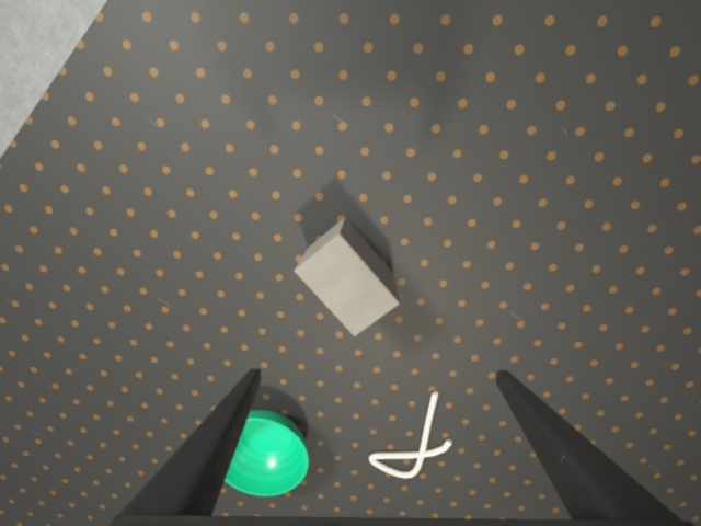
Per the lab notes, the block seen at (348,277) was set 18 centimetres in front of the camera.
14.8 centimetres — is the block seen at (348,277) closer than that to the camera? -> nope
